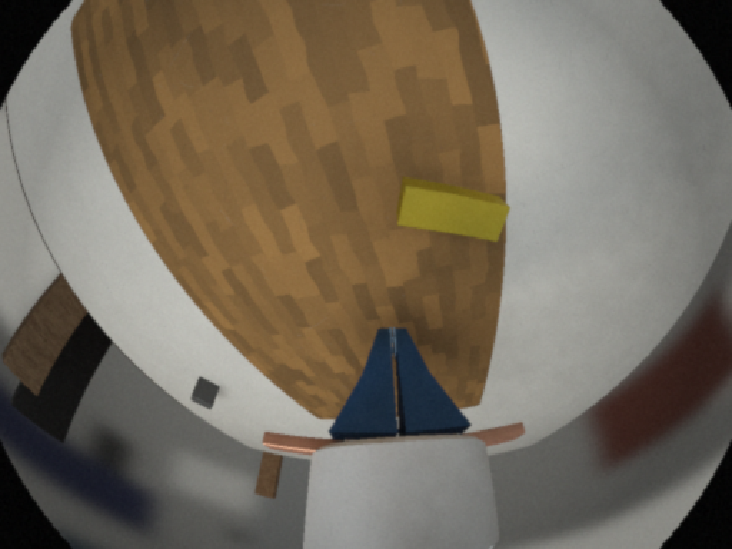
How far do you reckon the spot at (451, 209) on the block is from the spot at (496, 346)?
About 156 mm
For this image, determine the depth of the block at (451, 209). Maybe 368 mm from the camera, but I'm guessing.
About 107 mm
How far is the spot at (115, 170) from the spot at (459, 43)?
About 228 mm
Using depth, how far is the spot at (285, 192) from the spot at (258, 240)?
About 38 mm
